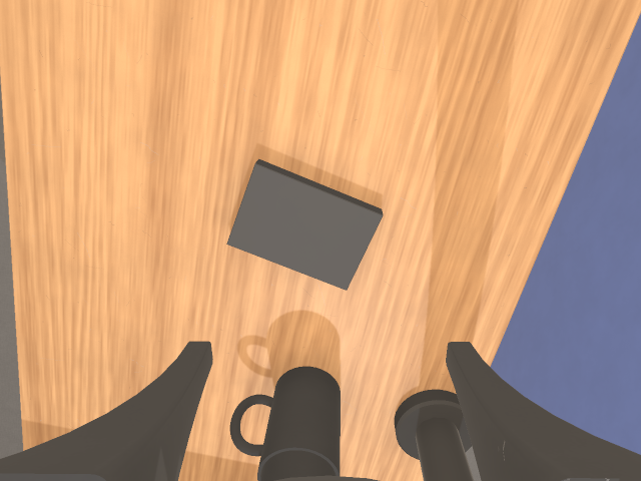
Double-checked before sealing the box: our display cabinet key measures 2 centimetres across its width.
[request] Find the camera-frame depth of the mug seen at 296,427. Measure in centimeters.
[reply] 41.3
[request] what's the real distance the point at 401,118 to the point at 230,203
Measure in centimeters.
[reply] 17.6
